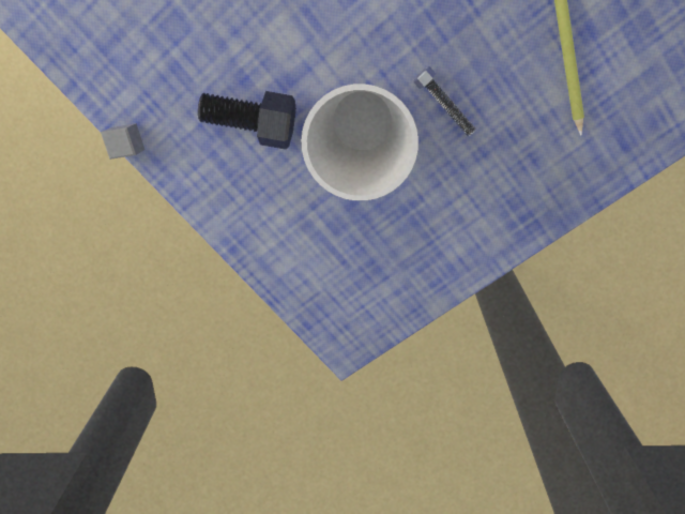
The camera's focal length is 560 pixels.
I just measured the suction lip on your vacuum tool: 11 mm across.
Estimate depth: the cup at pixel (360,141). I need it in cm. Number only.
38.4
